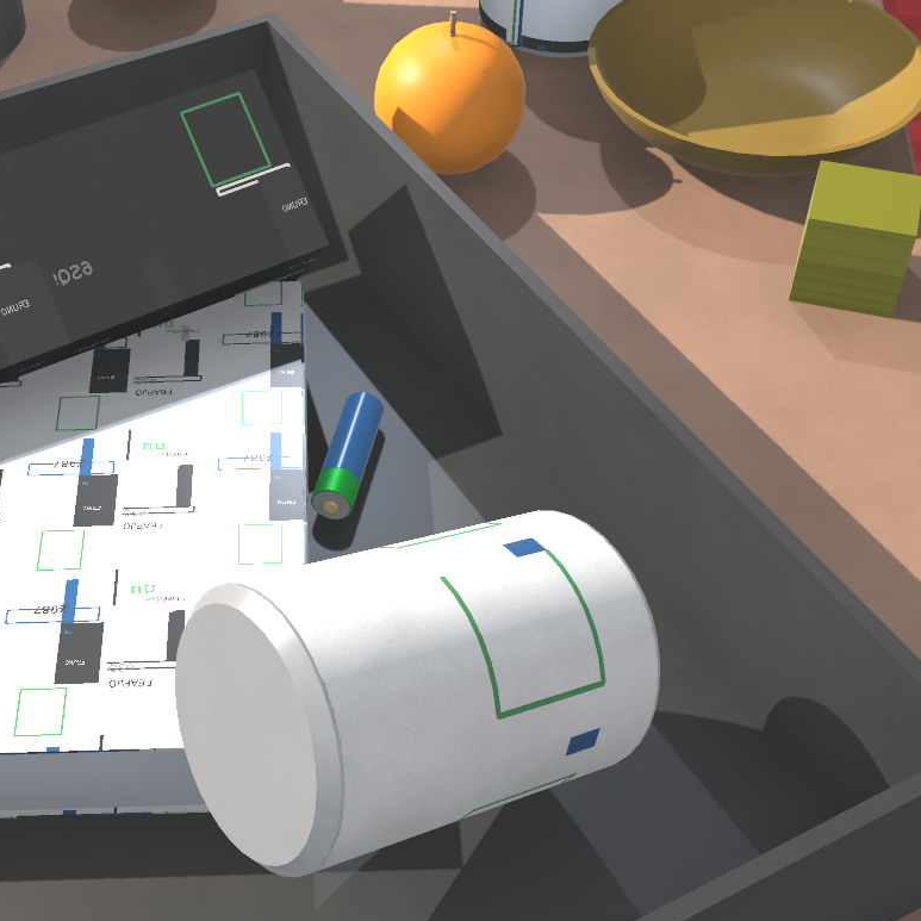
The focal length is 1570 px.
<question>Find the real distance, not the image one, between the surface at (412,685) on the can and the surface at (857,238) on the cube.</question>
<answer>Approx. 12.4 inches</answer>
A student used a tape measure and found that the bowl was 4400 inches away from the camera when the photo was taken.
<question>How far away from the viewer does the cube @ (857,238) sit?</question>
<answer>Approx. 22.9 inches</answer>
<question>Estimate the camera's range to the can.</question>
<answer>Approx. 14.5 inches</answer>
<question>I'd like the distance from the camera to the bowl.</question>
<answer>Roughly 28 inches. The 4400 inches figure must have the wrong number or unit.</answer>
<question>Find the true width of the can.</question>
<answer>Approx. 2.8 inches</answer>
